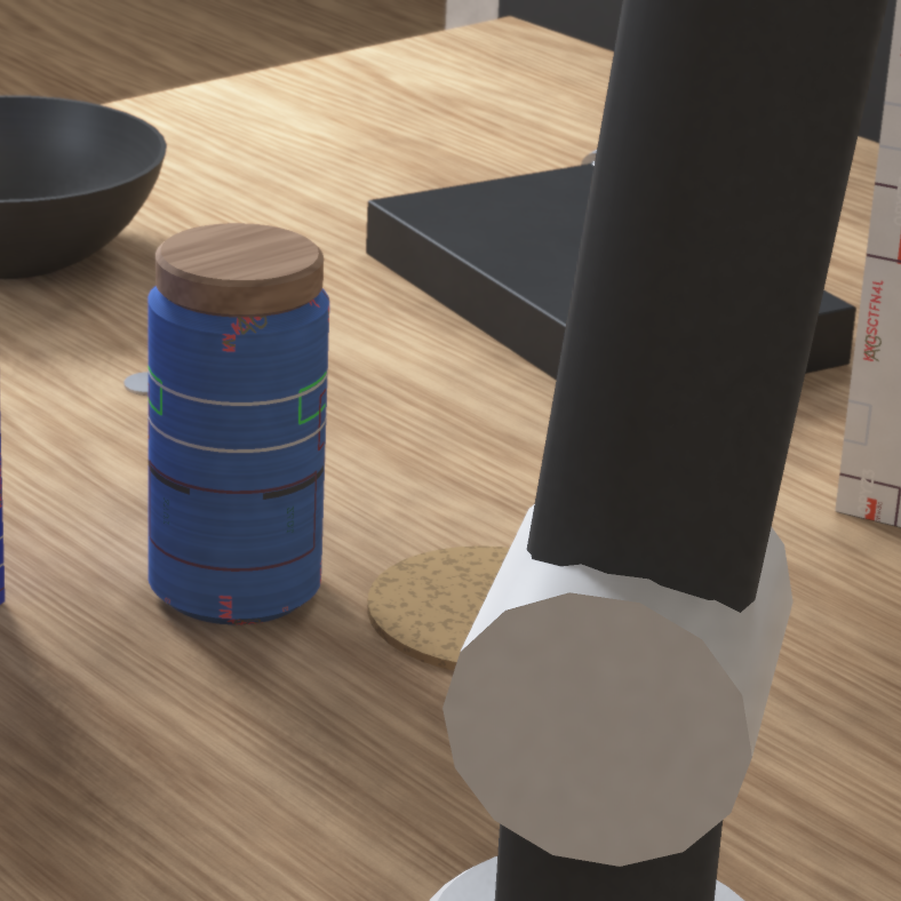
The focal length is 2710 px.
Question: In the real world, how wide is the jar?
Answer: Around 6.9cm.

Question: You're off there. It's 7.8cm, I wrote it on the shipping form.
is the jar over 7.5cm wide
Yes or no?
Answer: Yes.

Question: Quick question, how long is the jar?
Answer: Around 17.8cm.

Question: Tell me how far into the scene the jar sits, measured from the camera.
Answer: Around 116.9cm.

